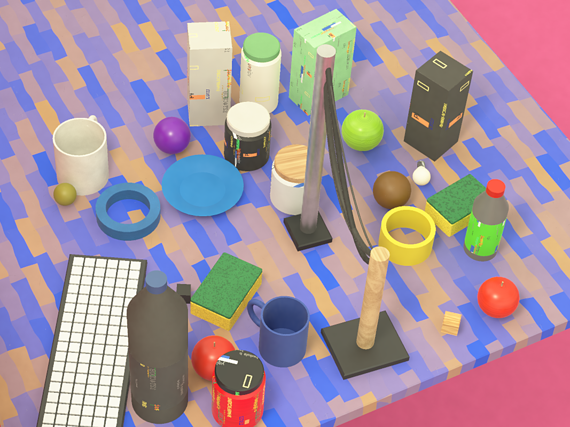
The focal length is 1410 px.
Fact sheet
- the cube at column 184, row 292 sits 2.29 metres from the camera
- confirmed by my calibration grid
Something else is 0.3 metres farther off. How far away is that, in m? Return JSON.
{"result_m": 2.59}
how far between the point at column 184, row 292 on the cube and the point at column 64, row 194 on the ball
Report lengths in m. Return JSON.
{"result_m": 0.29}
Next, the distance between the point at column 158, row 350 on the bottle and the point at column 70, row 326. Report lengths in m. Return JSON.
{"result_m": 0.29}
